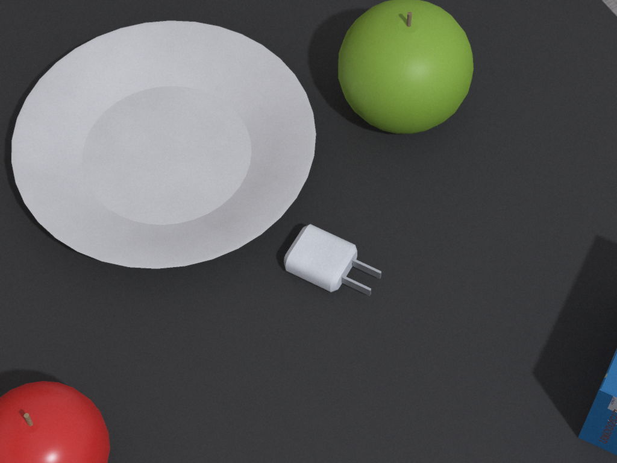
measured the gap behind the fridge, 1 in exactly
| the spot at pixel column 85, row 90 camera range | 31.4 in |
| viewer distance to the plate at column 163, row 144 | 30.8 in |
